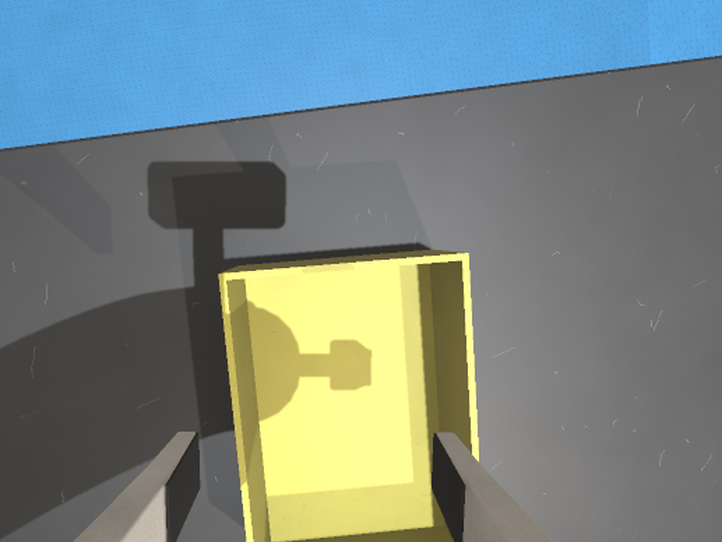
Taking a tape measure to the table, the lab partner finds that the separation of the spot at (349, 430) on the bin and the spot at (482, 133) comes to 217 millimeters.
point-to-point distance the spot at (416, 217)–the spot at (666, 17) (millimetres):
1274
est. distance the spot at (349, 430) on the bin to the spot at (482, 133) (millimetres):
217
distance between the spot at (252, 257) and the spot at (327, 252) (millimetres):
50
